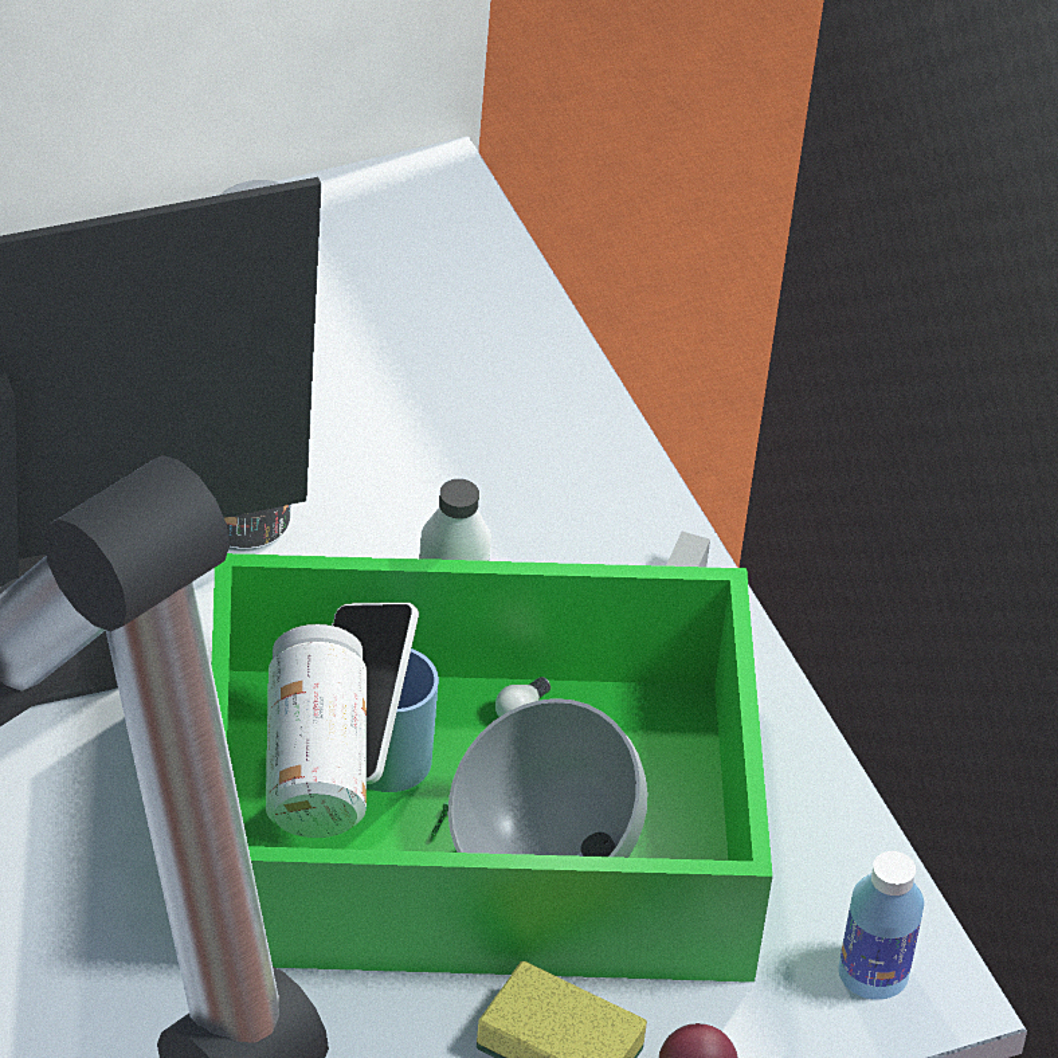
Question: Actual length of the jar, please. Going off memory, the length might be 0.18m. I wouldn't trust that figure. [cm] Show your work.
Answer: Distance ≈ 316.5 cm
Endpoints: (316, 624), (316, 837)
Size in pixels = 837 − 624 = 213 px
Focal length ≈ 4380 px
Physical size = distance × size in pixels / focal length = 316.5 × 213 / 4380 = 15.4 cm
